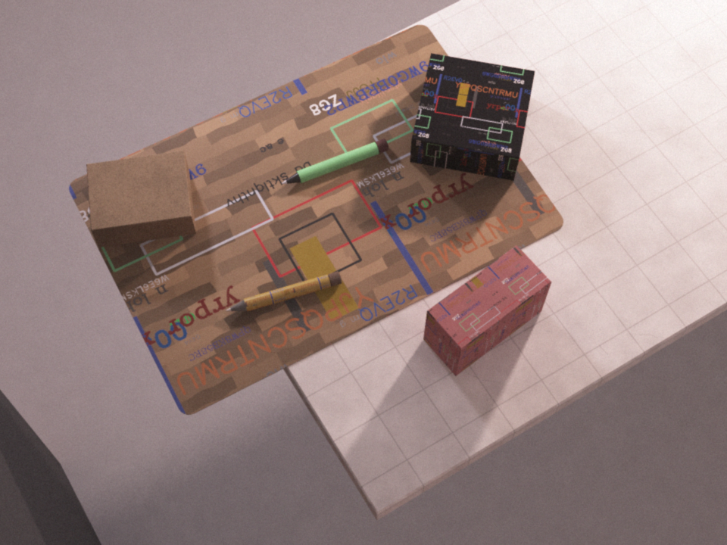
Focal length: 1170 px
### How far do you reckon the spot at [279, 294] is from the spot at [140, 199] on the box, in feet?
0.6

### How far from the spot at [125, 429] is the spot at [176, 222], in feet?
2.7

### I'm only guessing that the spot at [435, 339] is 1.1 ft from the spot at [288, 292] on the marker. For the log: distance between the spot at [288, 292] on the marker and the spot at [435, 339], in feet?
0.6

